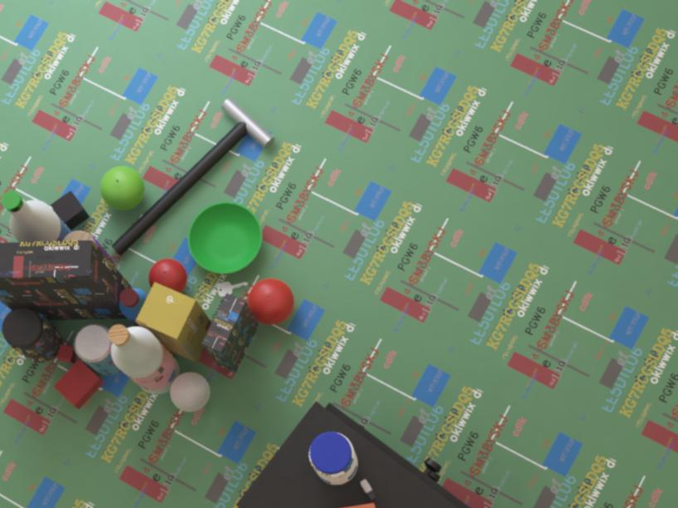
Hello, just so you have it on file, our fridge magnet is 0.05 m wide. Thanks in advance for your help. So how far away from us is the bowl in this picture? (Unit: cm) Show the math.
Real size ≈ 12.7 cm
Edge pixels: (188, 237), (261, 237)
Apparent size = 261 − 188 = 73 px
Focal length ≈ 1290 px
Depth = focal length × real size ÷ apparent size = 1290 × 12.7 ÷ 73 = 224.4 cm
